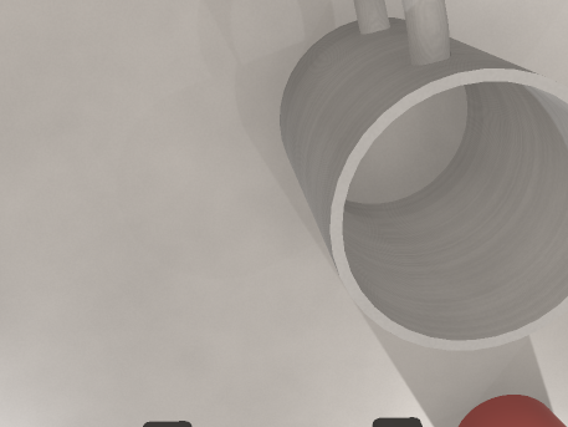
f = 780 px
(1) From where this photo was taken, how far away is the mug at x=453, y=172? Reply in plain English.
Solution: It's about 29.5cm away.
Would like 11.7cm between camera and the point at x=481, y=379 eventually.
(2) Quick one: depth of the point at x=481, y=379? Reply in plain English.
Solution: Somewhere near 34.2cm.
